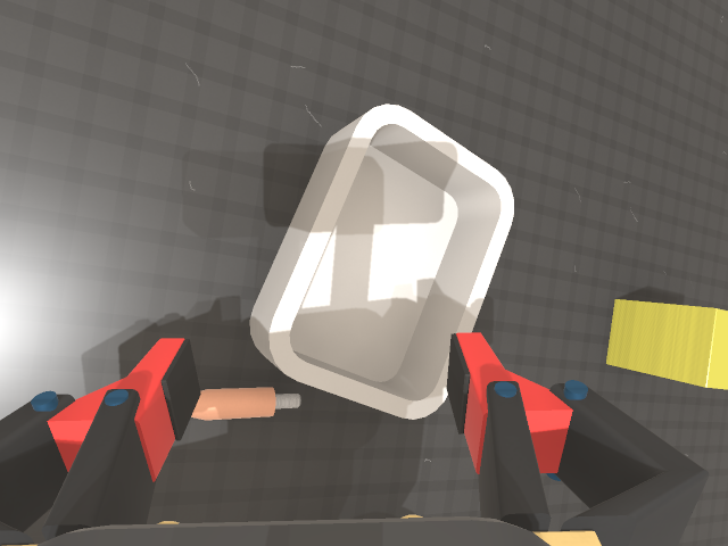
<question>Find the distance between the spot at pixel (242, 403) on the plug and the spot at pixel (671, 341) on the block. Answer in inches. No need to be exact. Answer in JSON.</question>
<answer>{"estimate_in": 8}</answer>
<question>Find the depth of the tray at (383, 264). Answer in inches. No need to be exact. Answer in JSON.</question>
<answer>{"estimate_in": 8}</answer>
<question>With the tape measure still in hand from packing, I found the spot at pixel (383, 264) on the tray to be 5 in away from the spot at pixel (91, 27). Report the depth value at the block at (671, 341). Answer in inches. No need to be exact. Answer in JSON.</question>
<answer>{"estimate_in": 9}</answer>
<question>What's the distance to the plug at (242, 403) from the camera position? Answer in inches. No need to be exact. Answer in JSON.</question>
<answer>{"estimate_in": 6}</answer>
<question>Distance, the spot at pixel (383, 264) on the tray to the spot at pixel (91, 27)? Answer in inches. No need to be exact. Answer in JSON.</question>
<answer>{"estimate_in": 5}</answer>
